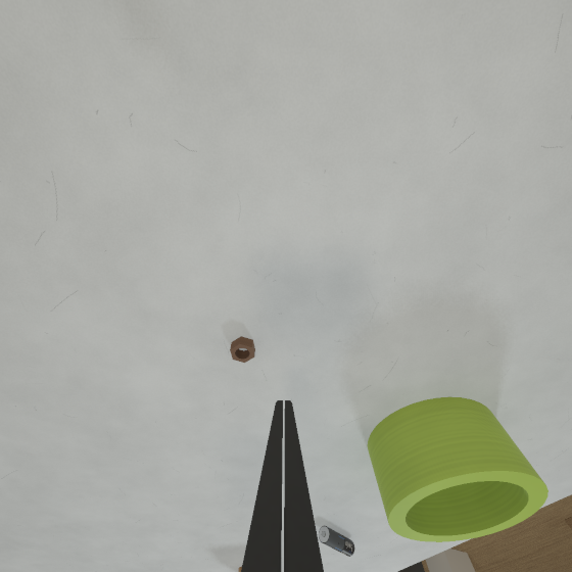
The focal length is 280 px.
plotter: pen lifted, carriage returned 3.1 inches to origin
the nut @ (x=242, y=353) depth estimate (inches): 6.5
